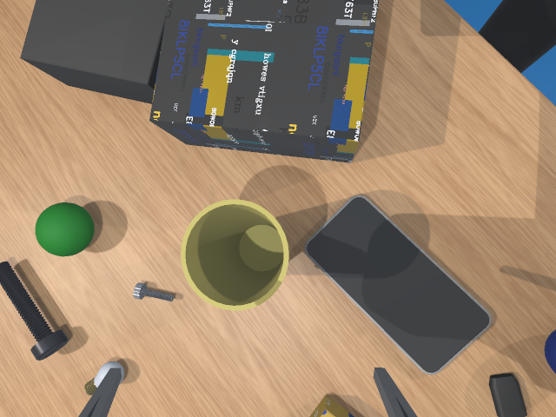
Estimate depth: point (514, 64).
587 mm

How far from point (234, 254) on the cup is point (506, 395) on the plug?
230 mm

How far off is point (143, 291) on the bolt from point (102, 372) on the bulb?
77 mm

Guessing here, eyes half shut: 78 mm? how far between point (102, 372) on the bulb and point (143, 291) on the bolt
77 mm

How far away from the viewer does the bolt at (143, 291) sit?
348 mm

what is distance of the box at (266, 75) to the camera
274 mm

